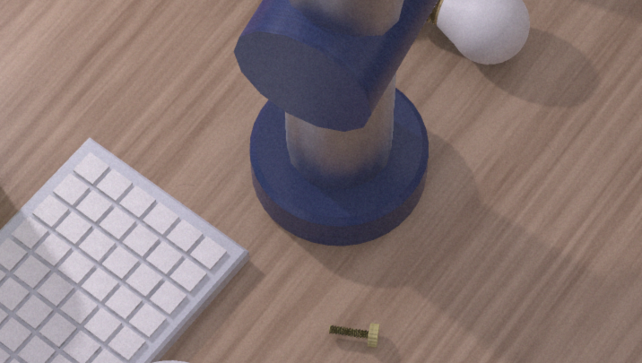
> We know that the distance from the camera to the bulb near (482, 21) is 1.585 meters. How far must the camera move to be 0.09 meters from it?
1.495 meters
